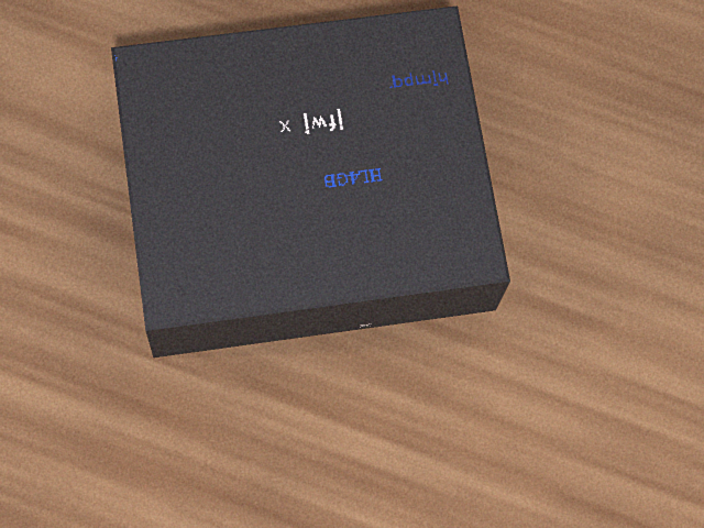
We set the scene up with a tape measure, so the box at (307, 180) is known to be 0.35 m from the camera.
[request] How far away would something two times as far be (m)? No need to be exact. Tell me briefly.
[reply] That would be 0.7 m.
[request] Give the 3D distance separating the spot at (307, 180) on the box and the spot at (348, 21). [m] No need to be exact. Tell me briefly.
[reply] Straight line: 0.04 m.
